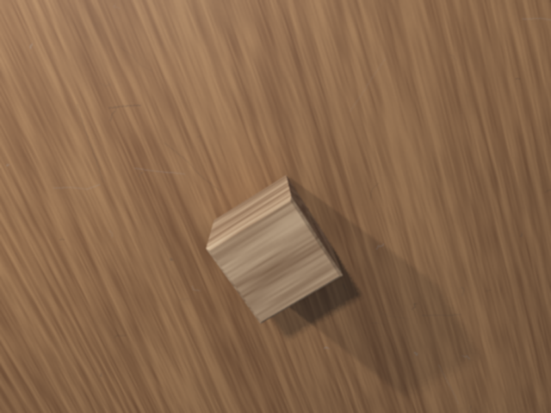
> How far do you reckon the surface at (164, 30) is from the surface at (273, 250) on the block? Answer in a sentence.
They're about 12 centimeters apart.
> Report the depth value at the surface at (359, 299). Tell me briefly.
Maybe 29.6 centimeters.
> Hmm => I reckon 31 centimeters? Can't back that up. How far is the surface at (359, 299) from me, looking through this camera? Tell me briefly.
About 29.6 centimeters from the camera.
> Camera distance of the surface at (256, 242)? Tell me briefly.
Looks like 23.6 centimeters.
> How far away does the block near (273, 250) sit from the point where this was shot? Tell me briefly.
About 23.7 centimeters.
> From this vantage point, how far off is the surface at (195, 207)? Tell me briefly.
27.8 centimeters or so.
